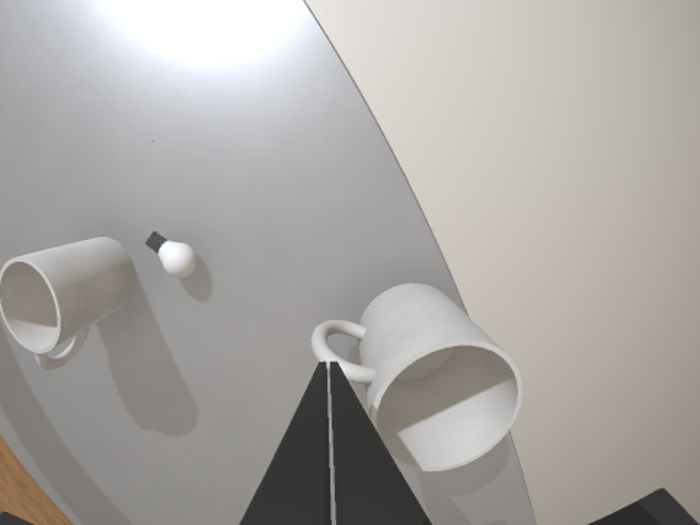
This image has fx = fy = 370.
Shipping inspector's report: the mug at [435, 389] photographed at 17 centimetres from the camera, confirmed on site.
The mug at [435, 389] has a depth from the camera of 17 centimetres.
